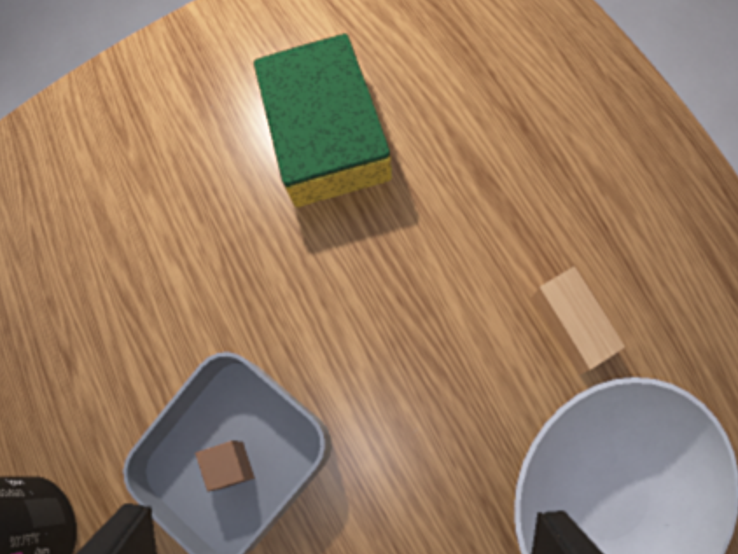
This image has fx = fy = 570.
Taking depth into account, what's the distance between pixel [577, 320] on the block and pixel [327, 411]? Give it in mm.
~169 millimeters.
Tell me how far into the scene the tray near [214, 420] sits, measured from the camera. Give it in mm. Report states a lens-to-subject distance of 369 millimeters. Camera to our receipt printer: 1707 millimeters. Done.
369 millimeters.
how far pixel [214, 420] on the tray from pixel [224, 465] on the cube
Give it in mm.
~43 millimeters.
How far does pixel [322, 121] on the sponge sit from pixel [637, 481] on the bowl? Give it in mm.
~324 millimeters.
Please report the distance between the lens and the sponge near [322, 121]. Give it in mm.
~387 millimeters.
